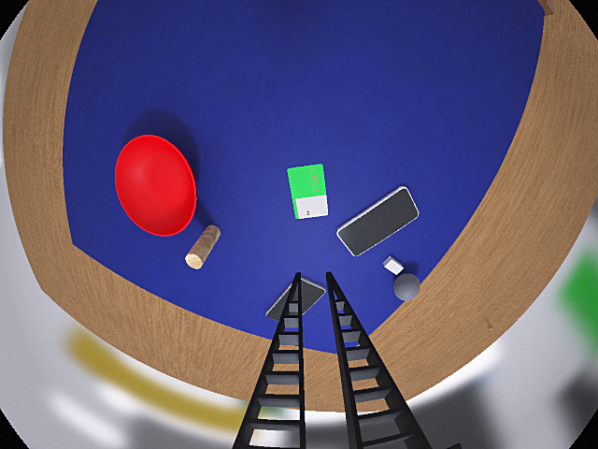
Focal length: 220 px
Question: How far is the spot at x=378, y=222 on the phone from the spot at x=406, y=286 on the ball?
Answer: 14.5 centimetres

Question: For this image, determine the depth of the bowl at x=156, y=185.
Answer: 32.9 centimetres

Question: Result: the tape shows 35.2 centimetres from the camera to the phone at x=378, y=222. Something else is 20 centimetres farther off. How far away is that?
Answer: 55.2 centimetres

